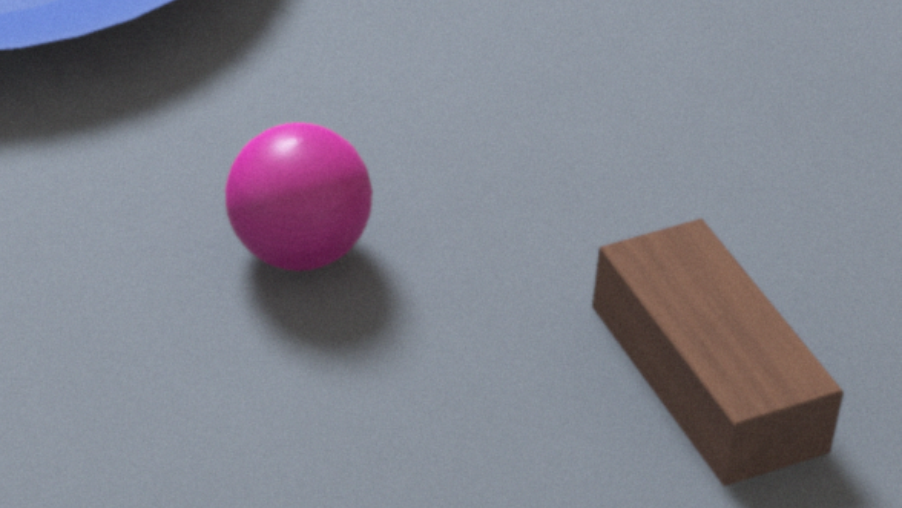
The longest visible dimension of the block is 7 centimeters.
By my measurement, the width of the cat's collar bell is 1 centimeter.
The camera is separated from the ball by 63 centimeters.
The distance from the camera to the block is 60 centimeters.
